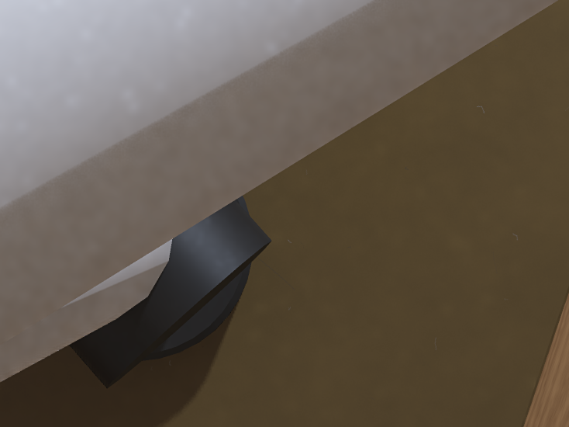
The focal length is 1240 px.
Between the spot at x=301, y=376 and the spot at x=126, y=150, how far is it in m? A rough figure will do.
0.58

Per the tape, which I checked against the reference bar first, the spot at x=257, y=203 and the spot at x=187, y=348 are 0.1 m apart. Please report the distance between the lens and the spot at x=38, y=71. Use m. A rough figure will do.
0.19

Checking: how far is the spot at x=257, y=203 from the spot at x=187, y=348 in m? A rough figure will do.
0.1

